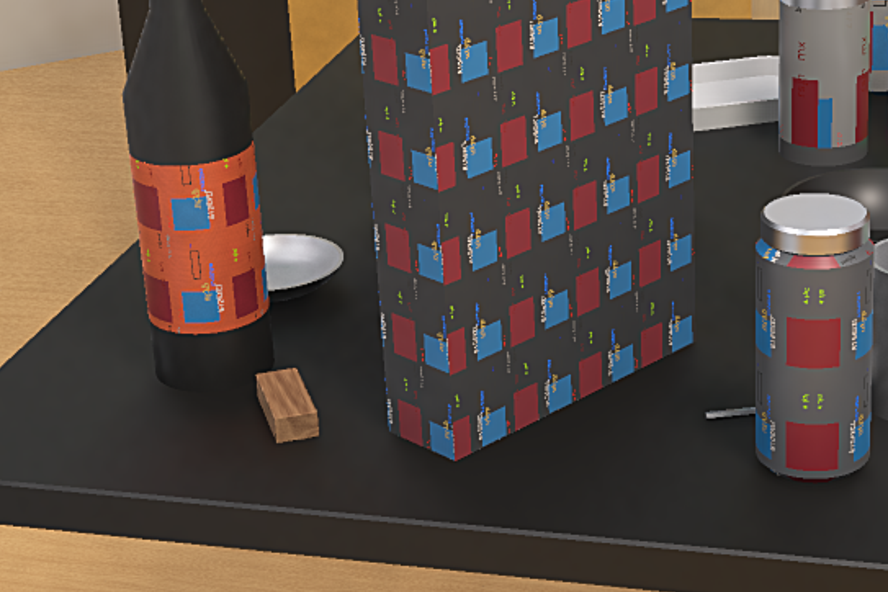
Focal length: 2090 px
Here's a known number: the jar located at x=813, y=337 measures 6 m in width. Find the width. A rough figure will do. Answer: That 6 m doesn't fit this picture. I'd estimate 6 cm.
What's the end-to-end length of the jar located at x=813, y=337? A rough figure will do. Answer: Approximately 16 cm.
